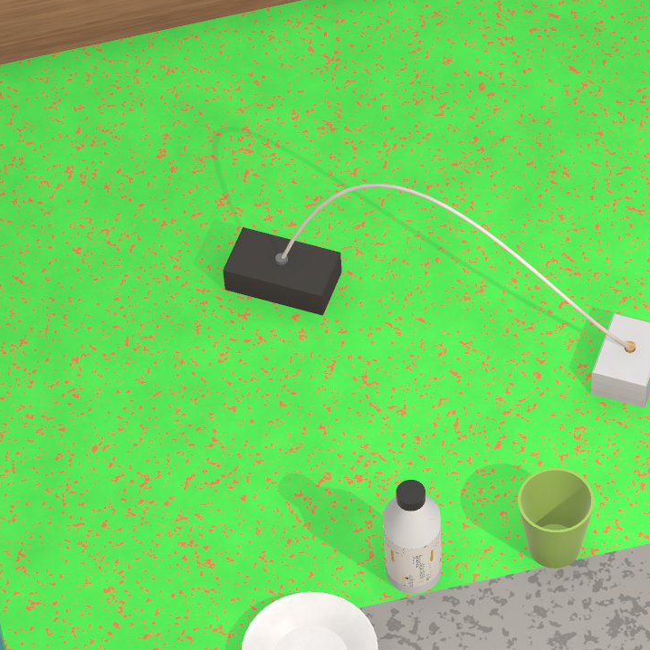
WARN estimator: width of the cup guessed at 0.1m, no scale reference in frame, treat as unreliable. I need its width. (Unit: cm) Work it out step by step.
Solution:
Distance from the camera ≈ 325.4 cm
Edge pixels: (521, 518), (589, 518)
Apparent size = 589 - 521 = 68 px
Focal length ≈ 3090 px
Physical size = distance from the camera × apparent size / focal length = 325.4 × 68 / 3090 = 7.2 cm
